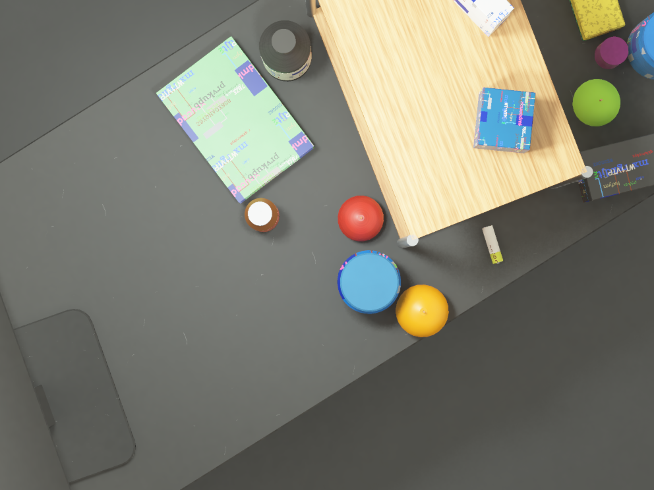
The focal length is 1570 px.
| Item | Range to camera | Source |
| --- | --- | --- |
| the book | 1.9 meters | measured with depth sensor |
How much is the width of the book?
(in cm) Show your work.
Depth ≈ 190.0 cm (your figure)
Edge pixels: (198, 148), (272, 92)
Apparent span = √((272 − 198)² + (148 − 92)²) = 93 px
Real span = depth × apparent span / focal length = 190.0 × 93 / 1570 = 11.3 cm
